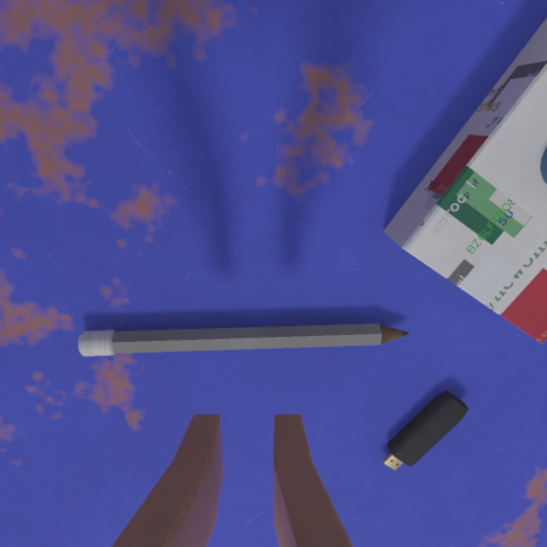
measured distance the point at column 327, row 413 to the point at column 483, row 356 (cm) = 7.1
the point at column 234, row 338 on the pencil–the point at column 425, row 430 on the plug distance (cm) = 9.4
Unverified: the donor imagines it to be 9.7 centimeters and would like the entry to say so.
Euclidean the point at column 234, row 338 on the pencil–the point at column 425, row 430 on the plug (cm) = 9.4
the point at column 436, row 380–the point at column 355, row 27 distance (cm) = 14.2
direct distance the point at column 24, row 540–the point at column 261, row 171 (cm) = 20.9
